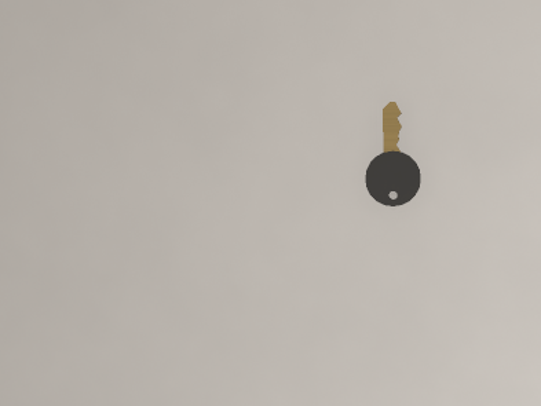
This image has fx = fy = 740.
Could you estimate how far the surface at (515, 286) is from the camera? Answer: 335 mm
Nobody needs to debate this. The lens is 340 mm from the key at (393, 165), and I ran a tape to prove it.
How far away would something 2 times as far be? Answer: 680 mm
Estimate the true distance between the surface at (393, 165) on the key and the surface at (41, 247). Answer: 181 mm
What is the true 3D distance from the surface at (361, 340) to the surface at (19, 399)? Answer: 181 mm
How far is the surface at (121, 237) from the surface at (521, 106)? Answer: 201 mm
